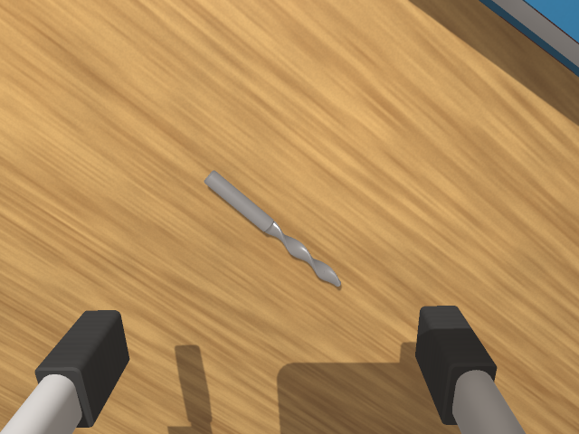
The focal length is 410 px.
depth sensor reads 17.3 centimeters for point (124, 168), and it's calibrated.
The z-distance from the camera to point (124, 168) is 17.3 centimeters.
